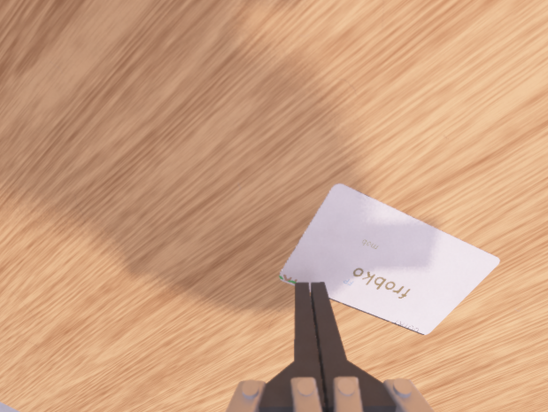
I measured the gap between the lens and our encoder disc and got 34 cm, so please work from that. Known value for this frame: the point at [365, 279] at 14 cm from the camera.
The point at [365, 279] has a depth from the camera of 14 cm.
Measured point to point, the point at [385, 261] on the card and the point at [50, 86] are 15 cm apart.
